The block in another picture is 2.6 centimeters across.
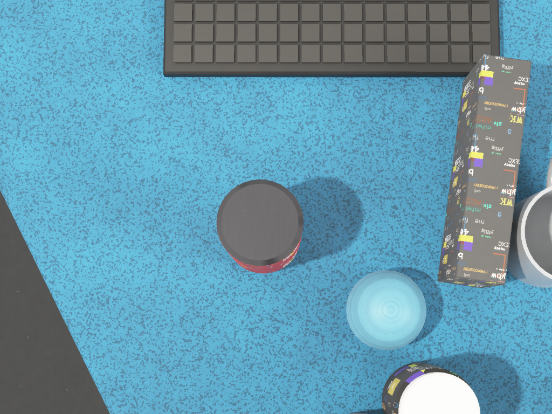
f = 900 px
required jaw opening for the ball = 6.5 centimeters
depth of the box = 71.6 centimeters
